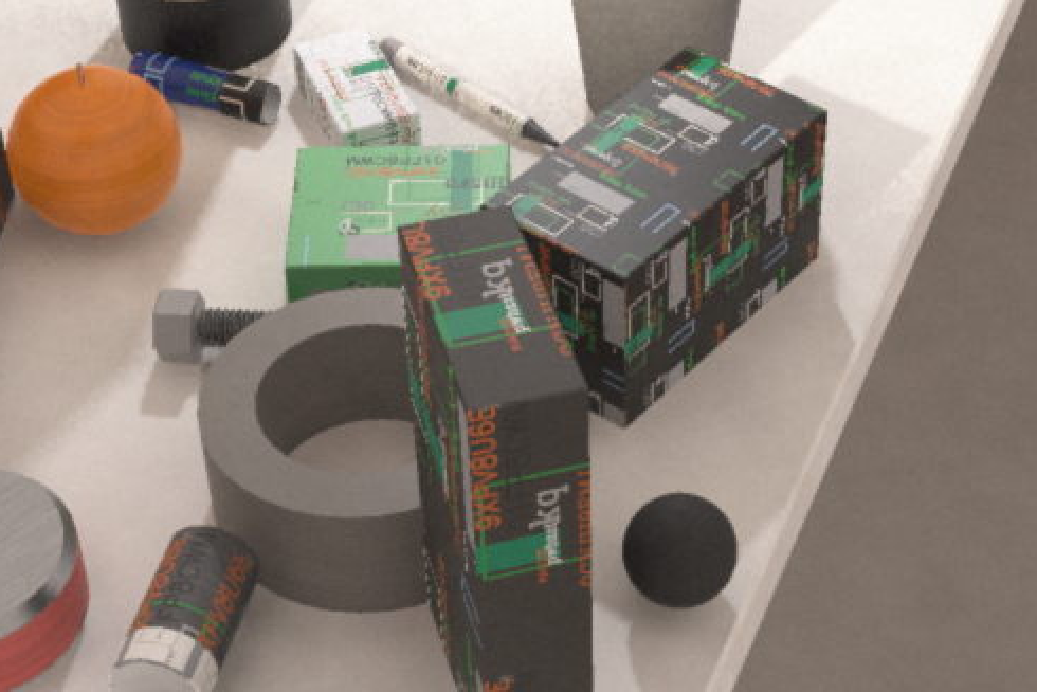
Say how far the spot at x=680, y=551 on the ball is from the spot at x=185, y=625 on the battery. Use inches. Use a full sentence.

The segment joining the spot at x=680, y=551 on the ball and the spot at x=185, y=625 on the battery has a length of 6.5 inches.

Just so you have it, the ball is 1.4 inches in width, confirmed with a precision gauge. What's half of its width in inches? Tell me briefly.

That comes to 0.7 inches.

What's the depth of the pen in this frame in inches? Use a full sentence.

The distance from the camera to the pen is 38.3 inches.

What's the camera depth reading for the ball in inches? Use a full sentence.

In camera coordinates, the ball has a depth of 30 inches.

